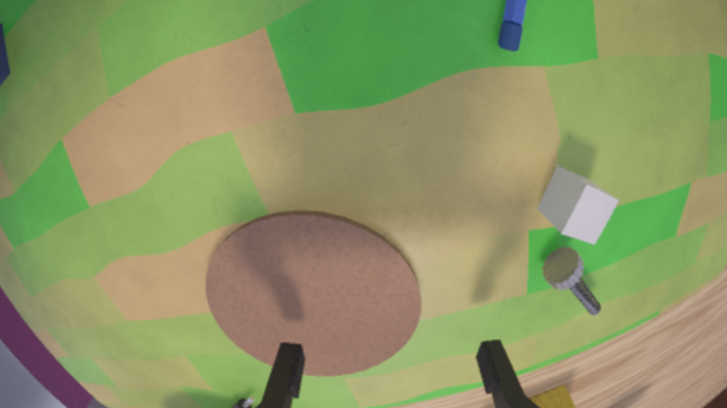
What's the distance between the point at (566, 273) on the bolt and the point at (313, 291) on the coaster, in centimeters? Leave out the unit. 10.8
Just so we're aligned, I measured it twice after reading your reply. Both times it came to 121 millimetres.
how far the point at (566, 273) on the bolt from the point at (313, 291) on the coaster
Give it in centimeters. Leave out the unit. 12.1
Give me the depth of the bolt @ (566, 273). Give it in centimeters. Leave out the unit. 12.8
